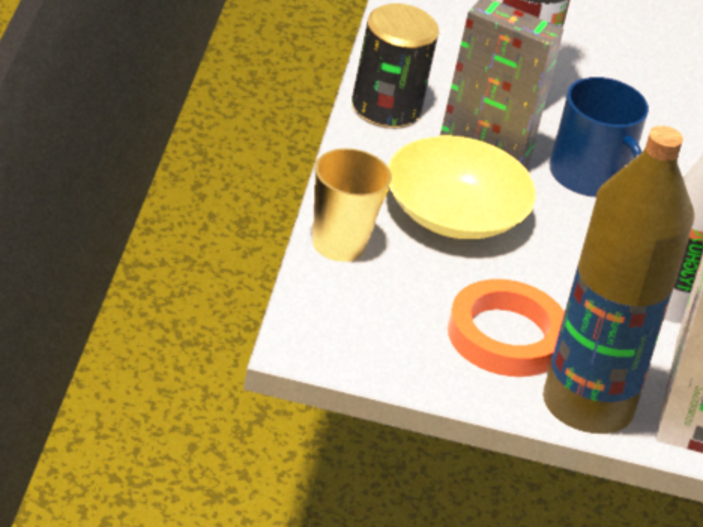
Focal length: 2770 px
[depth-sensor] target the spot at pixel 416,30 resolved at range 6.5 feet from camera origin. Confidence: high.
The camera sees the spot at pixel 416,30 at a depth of 6.5 feet.
